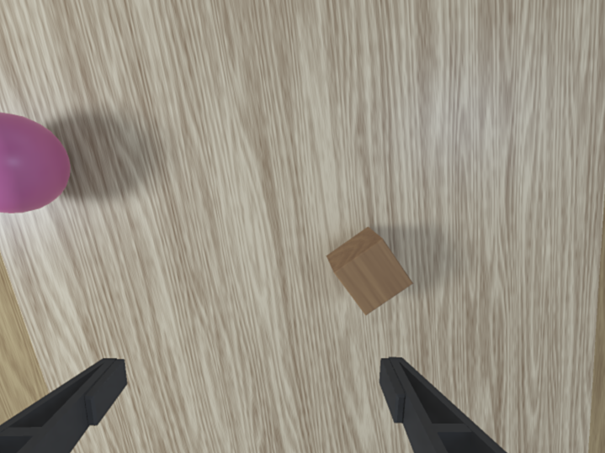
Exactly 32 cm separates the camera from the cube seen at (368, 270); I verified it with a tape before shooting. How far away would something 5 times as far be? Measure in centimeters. 160 cm
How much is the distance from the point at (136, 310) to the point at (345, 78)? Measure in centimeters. 33 cm
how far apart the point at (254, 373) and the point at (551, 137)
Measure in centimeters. 42 cm
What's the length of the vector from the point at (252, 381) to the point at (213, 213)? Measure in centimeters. 21 cm
